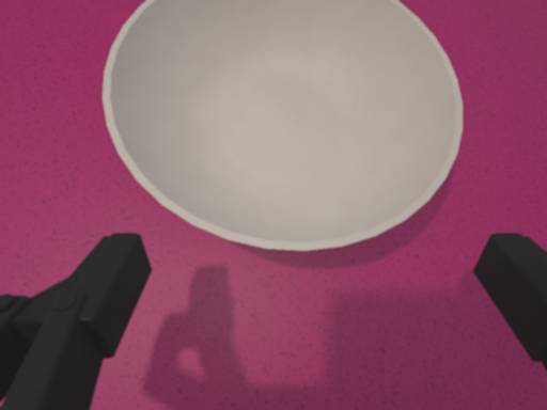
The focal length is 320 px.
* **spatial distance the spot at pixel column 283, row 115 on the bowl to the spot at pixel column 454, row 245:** 0.12m
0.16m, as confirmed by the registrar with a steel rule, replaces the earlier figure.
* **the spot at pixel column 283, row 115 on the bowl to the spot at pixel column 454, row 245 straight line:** 0.16m
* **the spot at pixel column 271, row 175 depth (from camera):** 0.23m
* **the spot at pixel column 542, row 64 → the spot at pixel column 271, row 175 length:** 0.29m
